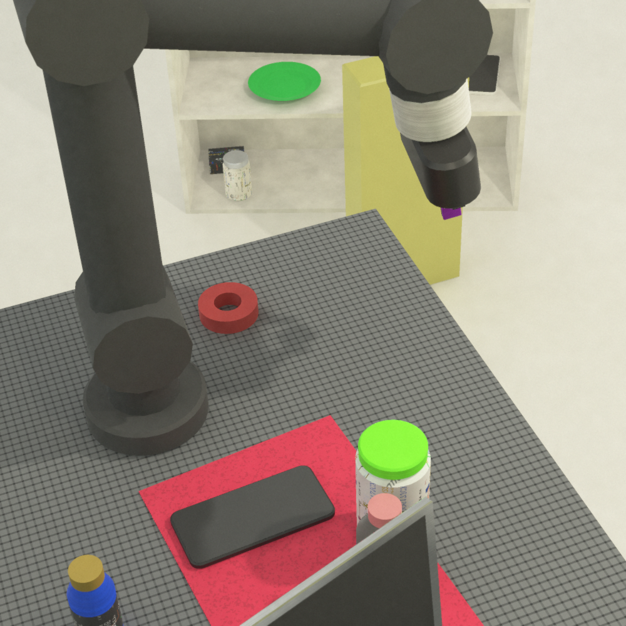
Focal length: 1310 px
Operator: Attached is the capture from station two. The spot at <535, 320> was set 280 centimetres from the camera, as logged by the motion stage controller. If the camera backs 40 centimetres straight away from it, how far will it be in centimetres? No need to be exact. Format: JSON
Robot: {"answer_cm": 320}
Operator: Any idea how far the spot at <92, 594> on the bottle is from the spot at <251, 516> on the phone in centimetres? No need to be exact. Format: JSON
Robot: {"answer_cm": 21}
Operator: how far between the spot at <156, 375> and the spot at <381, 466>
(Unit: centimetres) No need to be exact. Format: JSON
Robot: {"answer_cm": 27}
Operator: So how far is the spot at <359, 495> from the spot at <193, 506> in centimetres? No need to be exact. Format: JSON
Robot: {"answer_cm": 18}
